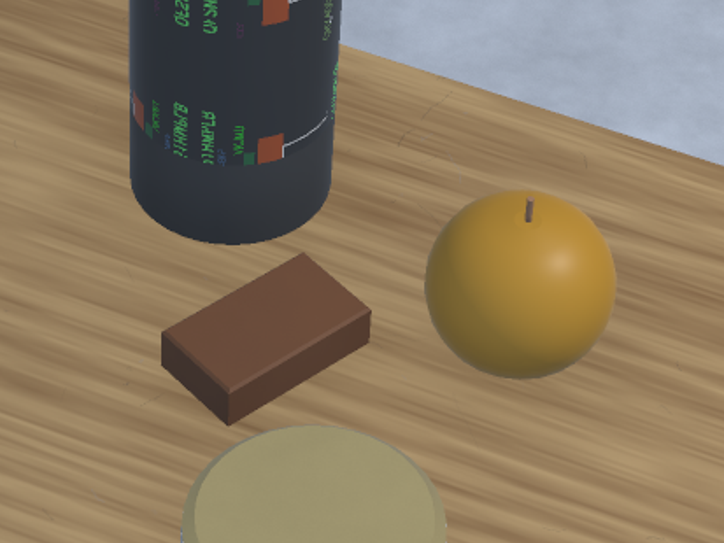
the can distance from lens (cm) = 89.9
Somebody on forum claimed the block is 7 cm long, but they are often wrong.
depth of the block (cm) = 98.6
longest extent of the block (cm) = 6.7
